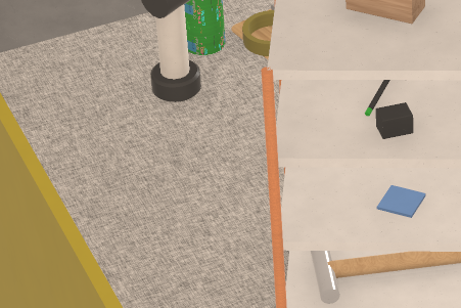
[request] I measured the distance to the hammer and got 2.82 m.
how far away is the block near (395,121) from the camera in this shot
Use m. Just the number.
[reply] 2.65
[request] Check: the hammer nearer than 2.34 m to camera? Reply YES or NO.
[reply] NO
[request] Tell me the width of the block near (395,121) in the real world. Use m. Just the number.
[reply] 0.04
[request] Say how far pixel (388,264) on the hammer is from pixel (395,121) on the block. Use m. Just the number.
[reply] 0.24
